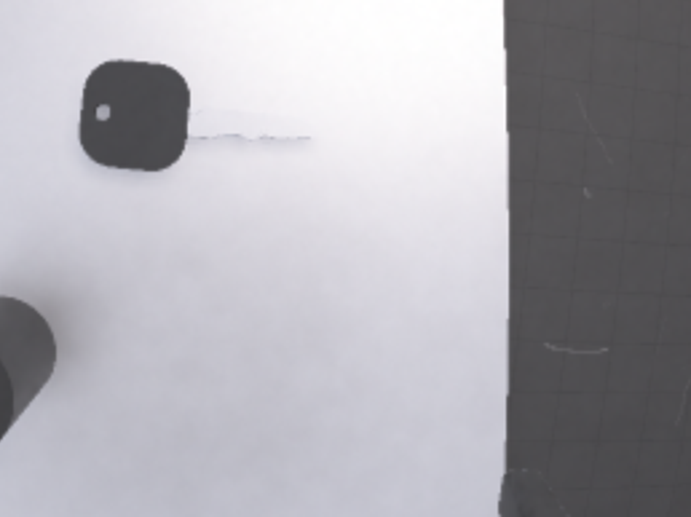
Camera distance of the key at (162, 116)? 208mm
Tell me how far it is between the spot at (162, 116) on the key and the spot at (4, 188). 44mm
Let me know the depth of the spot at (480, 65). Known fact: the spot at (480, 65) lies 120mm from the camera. 120mm
